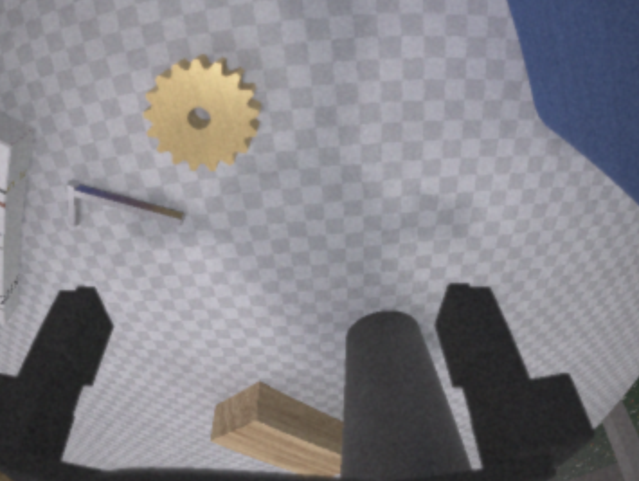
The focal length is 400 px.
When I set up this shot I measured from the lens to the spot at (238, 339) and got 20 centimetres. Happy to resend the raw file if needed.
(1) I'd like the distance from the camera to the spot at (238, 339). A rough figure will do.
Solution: 20 centimetres.
